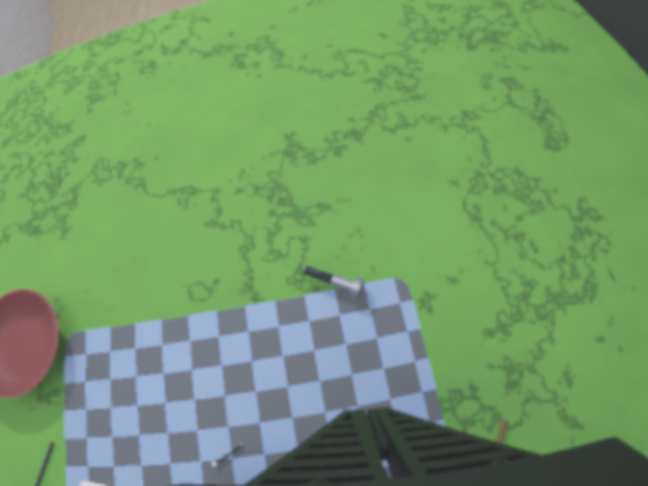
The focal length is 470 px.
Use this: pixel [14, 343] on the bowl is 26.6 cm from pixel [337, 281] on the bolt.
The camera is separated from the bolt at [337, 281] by 31.9 cm.
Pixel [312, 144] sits 39.4 cm from the camera.
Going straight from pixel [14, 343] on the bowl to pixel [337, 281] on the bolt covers 26.6 cm.
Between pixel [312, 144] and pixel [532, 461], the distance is 34.9 cm.
